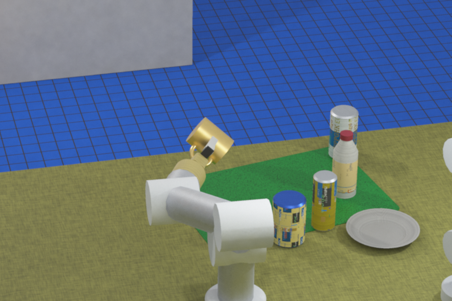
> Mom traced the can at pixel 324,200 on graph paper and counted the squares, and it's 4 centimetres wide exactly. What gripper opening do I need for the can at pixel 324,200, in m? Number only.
0.04
